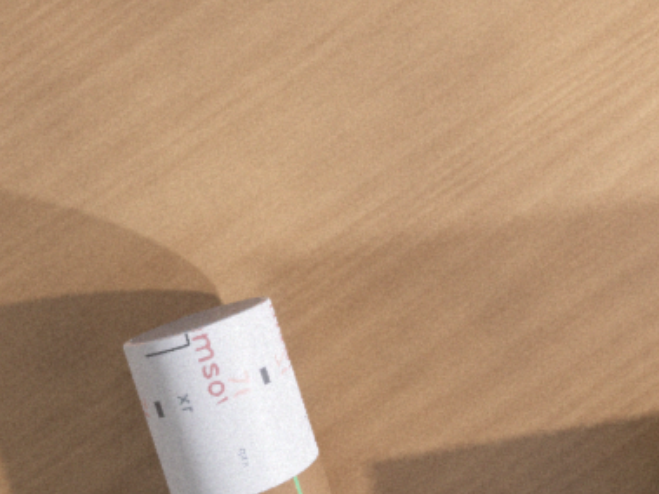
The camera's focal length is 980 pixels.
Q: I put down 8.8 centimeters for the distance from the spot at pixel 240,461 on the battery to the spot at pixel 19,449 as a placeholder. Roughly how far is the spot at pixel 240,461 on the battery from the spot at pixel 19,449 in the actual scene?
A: 6.3 centimeters
